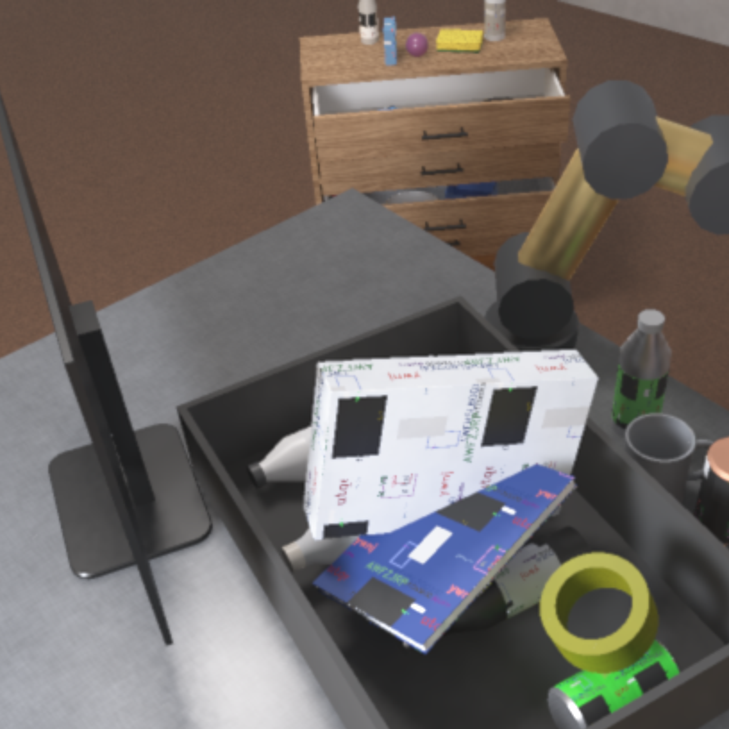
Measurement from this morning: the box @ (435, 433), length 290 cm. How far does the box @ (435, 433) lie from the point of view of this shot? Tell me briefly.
Somewhere near 1028 millimeters.
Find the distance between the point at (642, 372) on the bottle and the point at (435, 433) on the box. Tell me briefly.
approx 335 millimeters
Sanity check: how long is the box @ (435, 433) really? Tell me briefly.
290 cm can't be right. It looks like about 289 millimeters.
